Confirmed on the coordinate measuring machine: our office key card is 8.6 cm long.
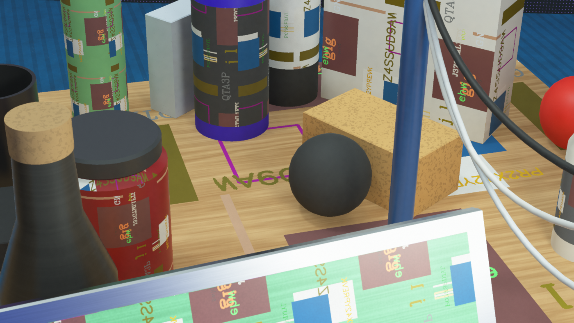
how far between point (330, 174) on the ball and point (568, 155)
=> 17.7 cm.
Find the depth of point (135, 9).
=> 338.7 cm.
